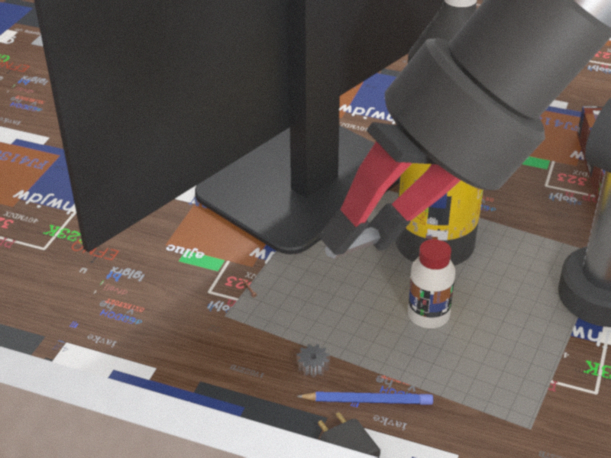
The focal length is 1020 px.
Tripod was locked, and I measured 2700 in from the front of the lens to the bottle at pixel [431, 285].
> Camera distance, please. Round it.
It looks closer to 39 in, so I'd double-check that 2700 in.
